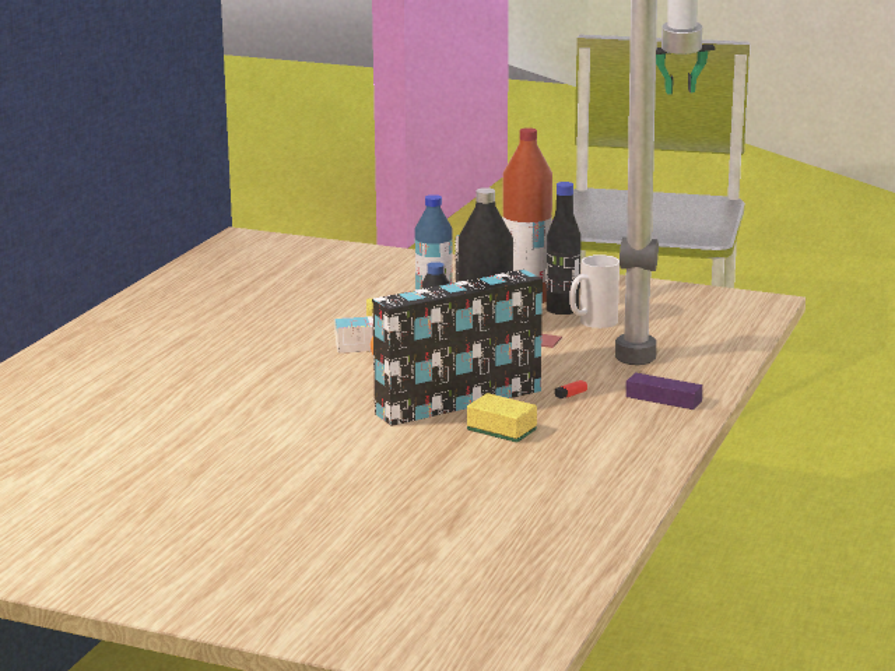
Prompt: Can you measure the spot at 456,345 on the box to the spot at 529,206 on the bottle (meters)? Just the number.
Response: 0.5

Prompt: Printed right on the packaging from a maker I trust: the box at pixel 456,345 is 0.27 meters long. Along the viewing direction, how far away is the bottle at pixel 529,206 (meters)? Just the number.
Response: 3.16

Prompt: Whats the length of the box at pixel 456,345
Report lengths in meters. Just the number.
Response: 0.27

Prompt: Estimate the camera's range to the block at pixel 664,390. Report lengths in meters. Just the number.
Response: 2.8

